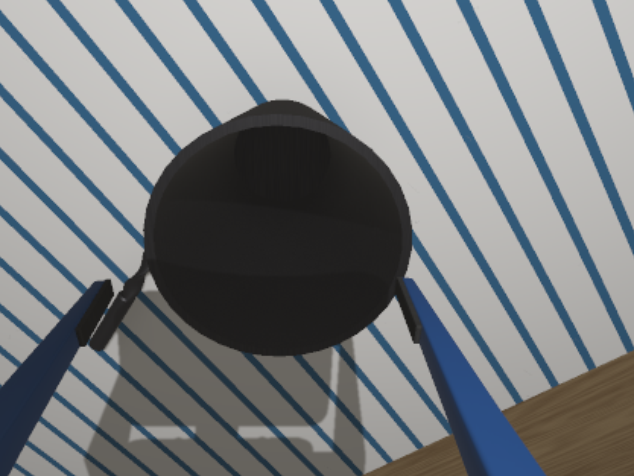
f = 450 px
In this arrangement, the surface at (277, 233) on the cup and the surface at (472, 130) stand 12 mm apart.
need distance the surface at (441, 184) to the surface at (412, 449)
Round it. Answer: 21 cm
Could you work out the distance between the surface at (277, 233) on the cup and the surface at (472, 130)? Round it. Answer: About 12 cm, going by the photo. Is 12 mm a typo?
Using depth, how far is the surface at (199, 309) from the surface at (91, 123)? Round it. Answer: 14 cm
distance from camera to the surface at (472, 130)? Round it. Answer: 24 cm
